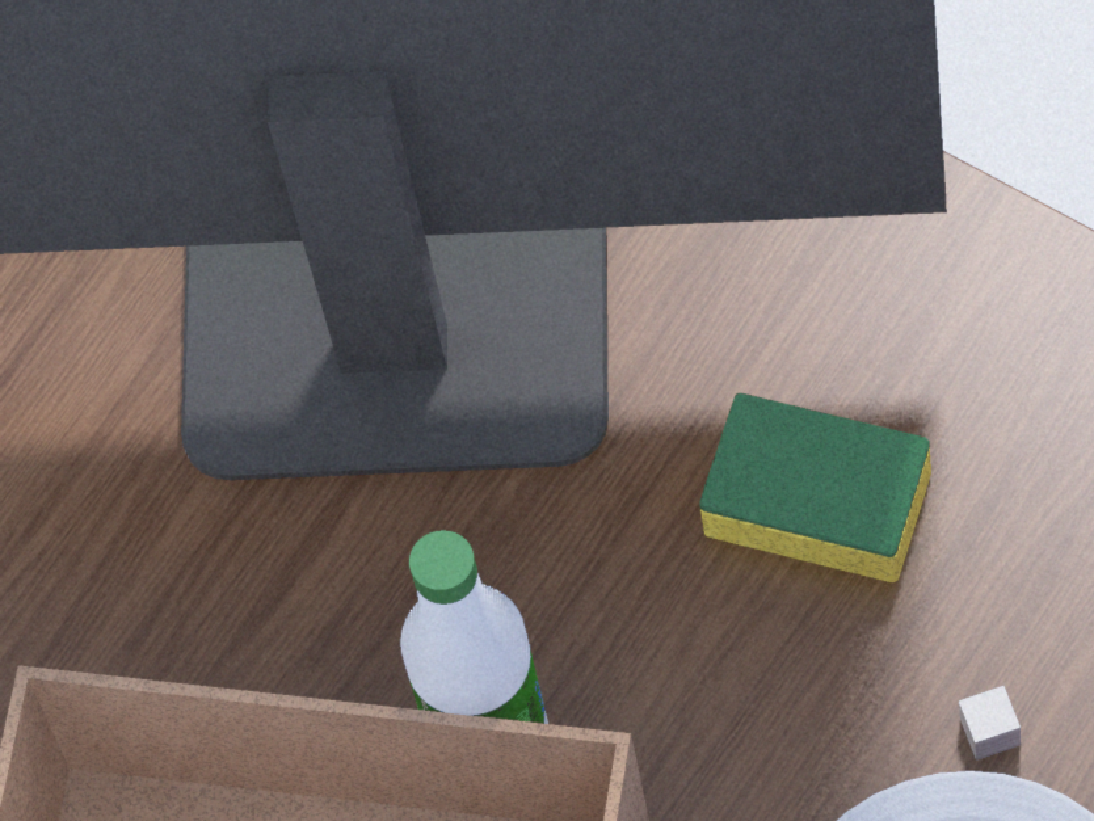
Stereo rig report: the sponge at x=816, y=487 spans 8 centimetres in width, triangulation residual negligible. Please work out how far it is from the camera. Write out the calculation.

Real size ~ 8.0 cm, as given
Endpoints: (798, 557), (833, 415)
Size in pixels = sqrt((833 - 798)**2 + (557 - 415)**2) = 146 px
Focal length ~ 5450 px
Depth = focal length * real size / size in pixels = 5450 * 8.0 / 146 = 298.6 cm
